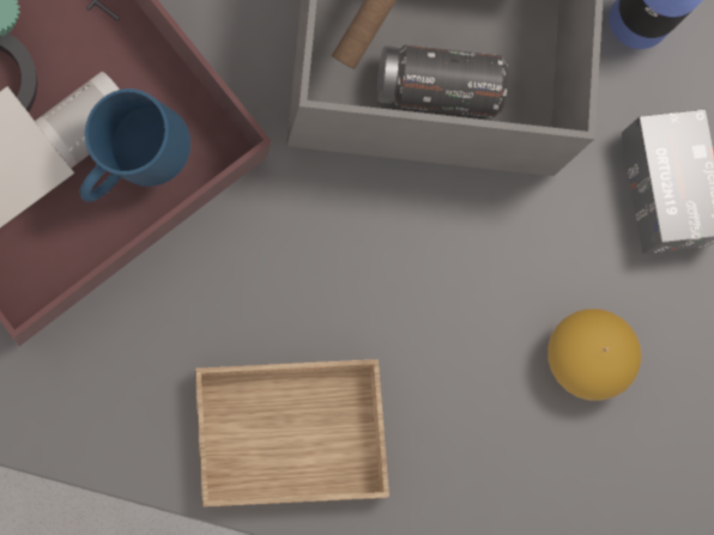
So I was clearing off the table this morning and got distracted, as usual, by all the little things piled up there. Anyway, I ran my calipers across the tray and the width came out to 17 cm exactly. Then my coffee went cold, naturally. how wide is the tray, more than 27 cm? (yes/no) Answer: no
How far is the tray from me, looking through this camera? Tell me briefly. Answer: The camera is 169 cm from the tray.
